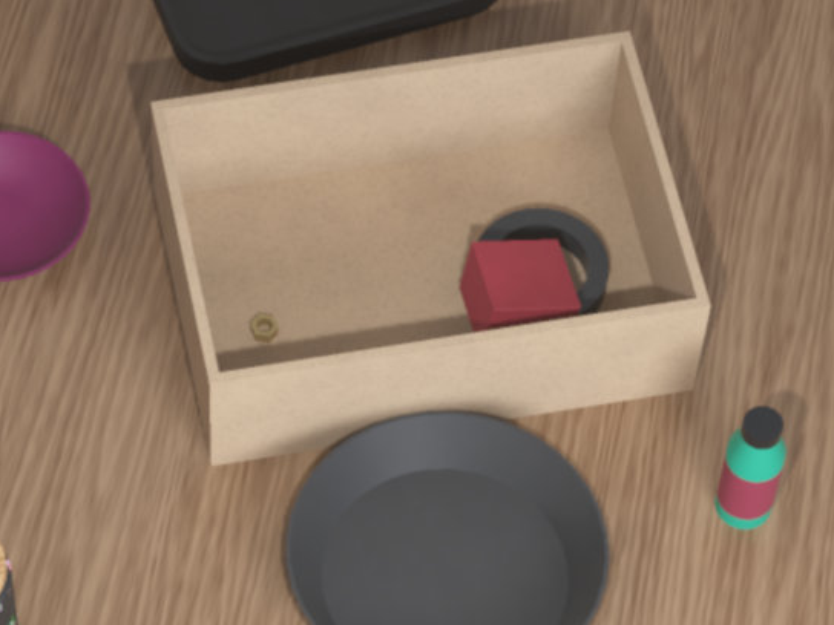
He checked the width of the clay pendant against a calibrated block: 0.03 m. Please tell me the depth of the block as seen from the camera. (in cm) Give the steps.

True size ~ 8.3 cm
Edge pixels: (461, 289), (568, 272)
Size in the image = sqrt((568 - 461)**2 + (289 - 272)**2) = 108 px
Focal length ~ 3500 px
Depth = focal length * true size / size in the image = 3500 * 8.3 / 108 = 269.0 cm
